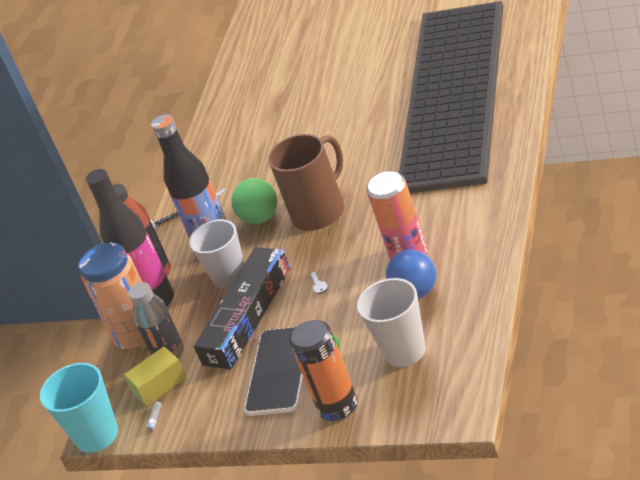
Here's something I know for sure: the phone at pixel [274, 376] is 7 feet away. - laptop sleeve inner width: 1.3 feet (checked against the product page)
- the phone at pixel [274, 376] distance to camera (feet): 7
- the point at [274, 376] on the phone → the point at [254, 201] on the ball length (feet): 1
